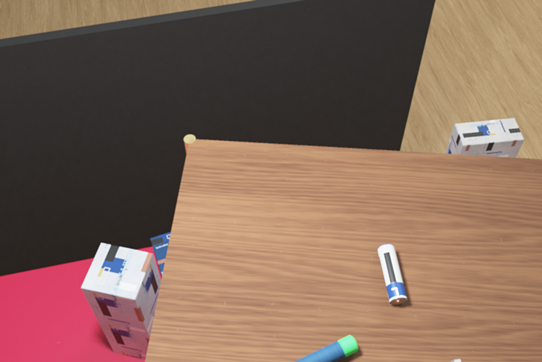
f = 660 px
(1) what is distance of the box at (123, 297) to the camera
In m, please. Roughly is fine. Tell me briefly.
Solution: Estimated at 0.75 metres.
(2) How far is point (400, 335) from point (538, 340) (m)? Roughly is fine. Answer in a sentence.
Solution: I get 0.11 metres.
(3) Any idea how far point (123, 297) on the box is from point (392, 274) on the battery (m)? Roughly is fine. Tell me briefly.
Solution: Somewhere around 0.35 metres.
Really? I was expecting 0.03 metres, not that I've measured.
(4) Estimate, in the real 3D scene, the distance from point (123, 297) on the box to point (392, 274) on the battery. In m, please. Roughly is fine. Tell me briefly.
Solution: Around 0.35 metres, point to point.
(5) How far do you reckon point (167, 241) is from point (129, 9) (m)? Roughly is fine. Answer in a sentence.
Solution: I get 1.94 metres.
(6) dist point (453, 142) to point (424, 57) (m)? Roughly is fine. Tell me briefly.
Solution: Looks like 1.62 metres.
